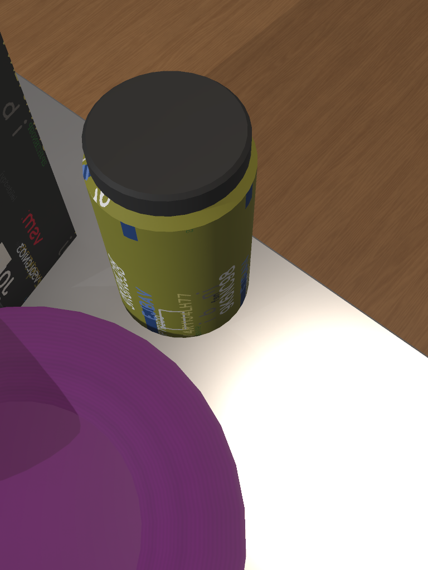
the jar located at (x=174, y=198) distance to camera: 0.262 m
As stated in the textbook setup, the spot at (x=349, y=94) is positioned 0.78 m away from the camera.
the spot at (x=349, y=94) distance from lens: 0.78 m
